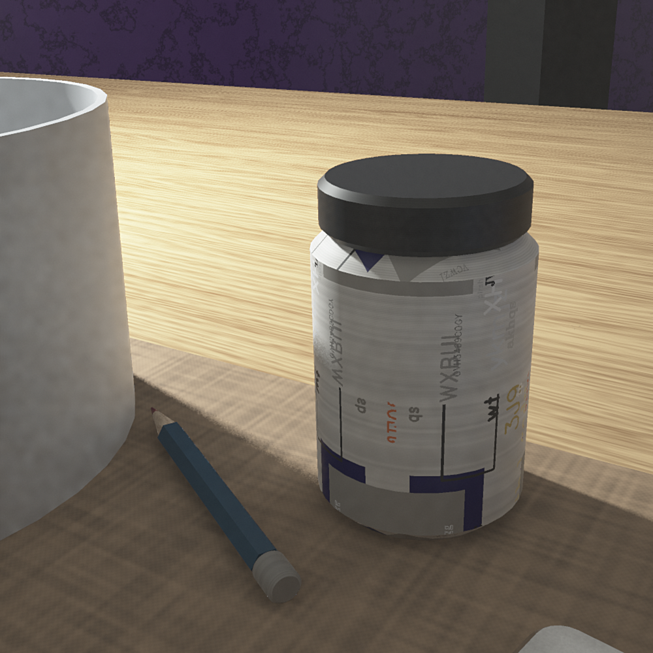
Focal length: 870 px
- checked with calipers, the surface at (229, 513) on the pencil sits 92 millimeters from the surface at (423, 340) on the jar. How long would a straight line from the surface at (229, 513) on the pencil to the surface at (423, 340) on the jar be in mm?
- 92 millimeters
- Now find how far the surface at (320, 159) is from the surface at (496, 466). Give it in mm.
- 646 millimeters
